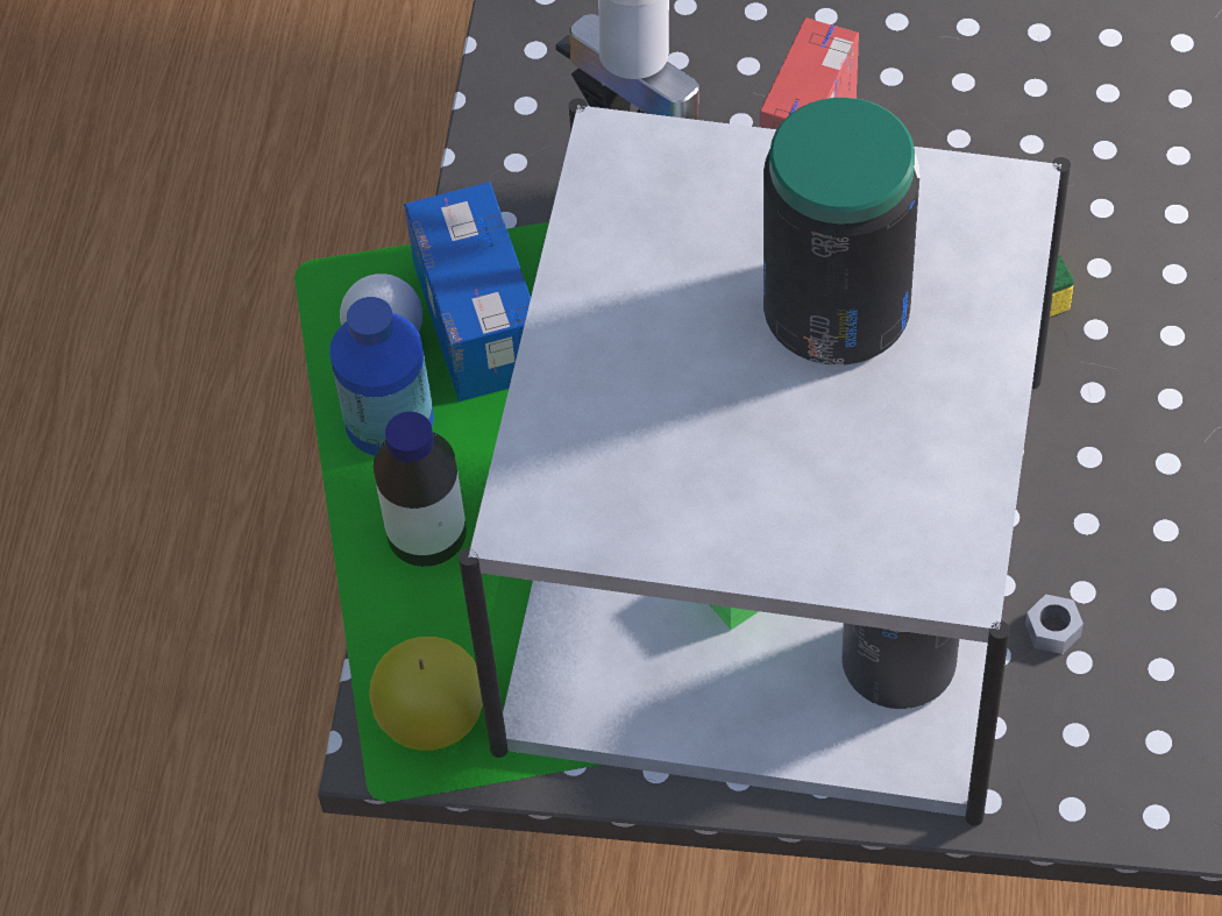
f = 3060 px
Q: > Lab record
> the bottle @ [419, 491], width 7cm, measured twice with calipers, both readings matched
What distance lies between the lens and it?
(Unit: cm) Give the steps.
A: Real size ≈ 7.0 cm (as stated)
Edge pixels: (379, 495), (459, 482)
Size in pixels = √((459 − 379)² + (495 − 482)²) = 81 px
Distance from the camera = focal length × real size / size in pixels = 3060 × 7.0 / 81 = 264.4 cm
